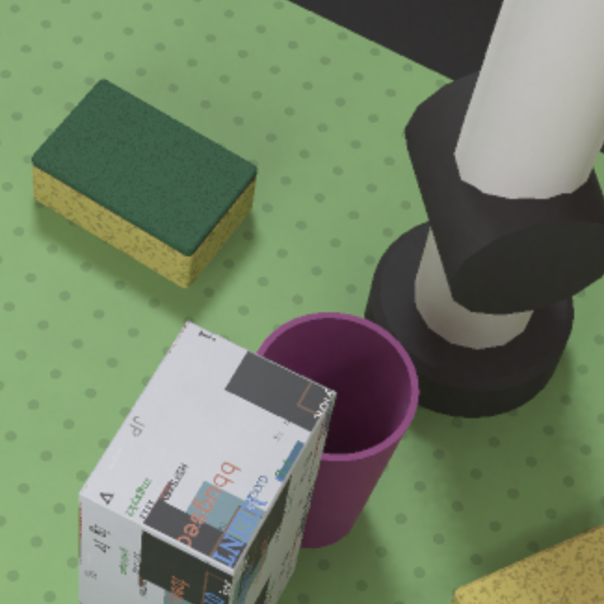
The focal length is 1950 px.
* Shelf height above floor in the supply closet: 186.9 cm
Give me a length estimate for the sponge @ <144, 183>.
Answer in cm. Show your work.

Distance from the camera: about 95.1 cm
Edge pixels: (57, 129), (231, 233)
Size in pixels = sqrt((231 - 57)^2 + (233 - 129)^2) = 203 px
Real size = distance from the camera * size in pixels / focal length = 95.1 * 203 / 1950 = 9.9 cm
